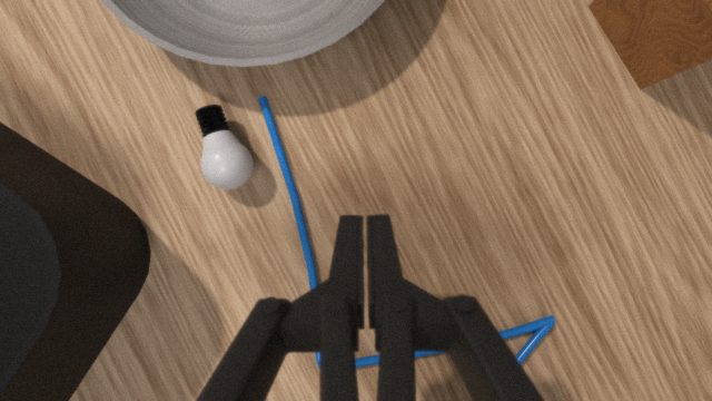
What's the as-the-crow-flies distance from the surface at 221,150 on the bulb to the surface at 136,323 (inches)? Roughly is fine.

4 inches

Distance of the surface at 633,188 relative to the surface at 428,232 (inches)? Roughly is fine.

4 inches

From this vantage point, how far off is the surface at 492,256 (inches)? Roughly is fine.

7 inches

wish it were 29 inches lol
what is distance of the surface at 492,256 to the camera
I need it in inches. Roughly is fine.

7 inches

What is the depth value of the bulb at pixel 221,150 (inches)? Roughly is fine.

6 inches

